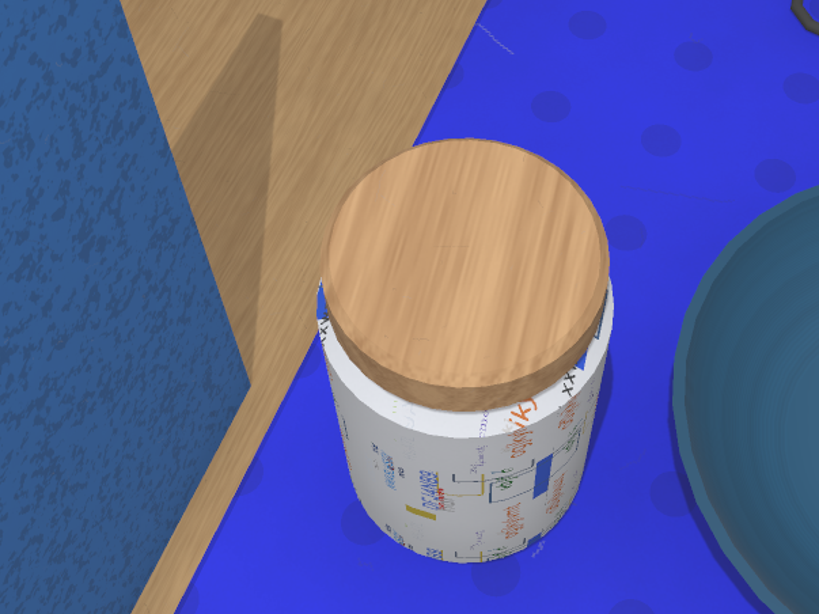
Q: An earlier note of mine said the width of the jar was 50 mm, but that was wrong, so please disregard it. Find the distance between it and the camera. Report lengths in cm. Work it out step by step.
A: Physical size ≈ 5.7 cm
Opposite edges: (323, 350), (606, 350)
Size in the image = 606 - 323 = 283 px
Focal length ≈ 1280 px
Depth = focal length * physical size / size in the image = 1280 * 5.7 / 283 = 25.8 cm
